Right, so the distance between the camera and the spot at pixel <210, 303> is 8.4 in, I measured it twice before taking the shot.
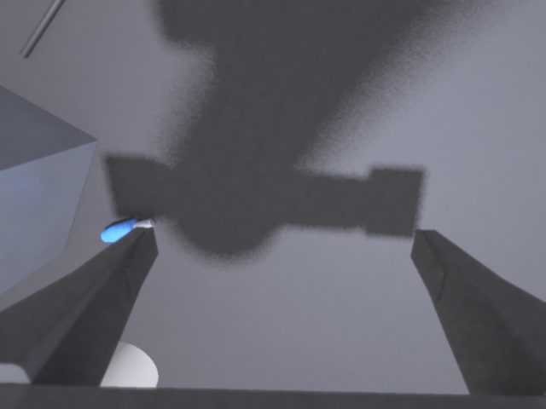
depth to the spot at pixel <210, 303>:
8.4 in.
